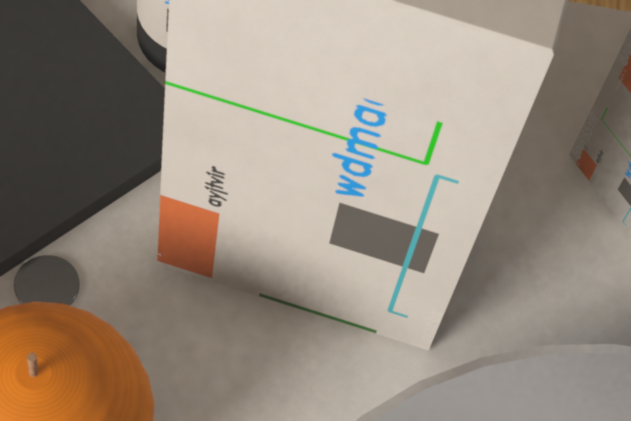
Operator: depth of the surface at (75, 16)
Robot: 527 mm
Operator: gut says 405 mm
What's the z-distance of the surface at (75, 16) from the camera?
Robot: 527 mm
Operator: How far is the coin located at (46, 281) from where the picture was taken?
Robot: 479 mm
